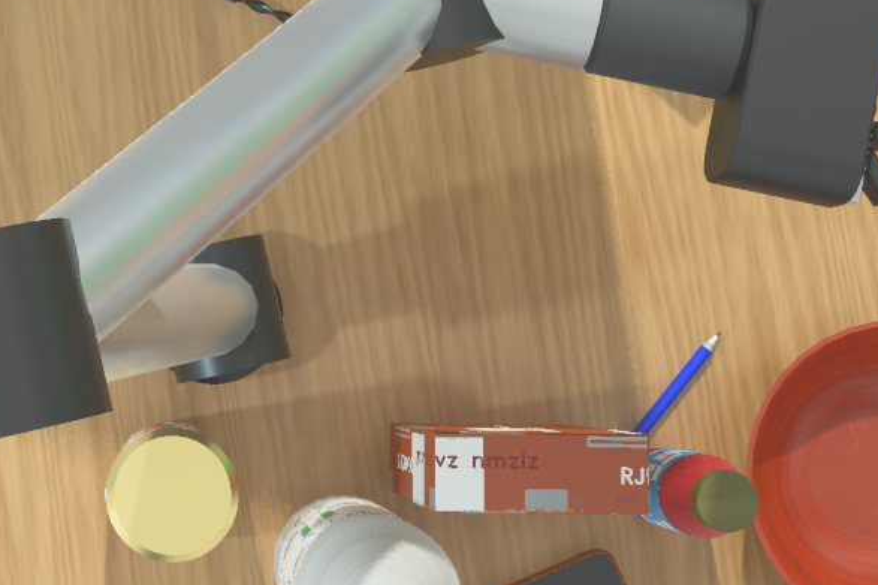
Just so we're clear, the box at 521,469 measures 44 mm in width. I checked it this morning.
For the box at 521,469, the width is 44 mm.
